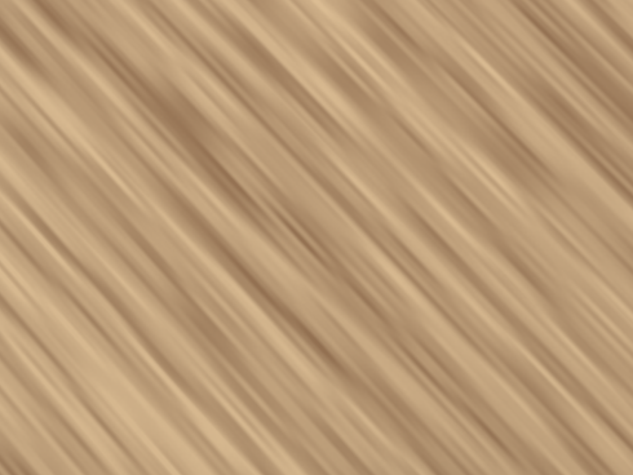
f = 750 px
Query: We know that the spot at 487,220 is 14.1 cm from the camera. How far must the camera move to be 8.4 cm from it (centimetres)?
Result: 5.7 cm
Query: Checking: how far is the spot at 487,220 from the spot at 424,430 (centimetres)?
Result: Approximately 4.1 cm
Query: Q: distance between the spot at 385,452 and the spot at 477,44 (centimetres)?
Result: Approximately 8 cm
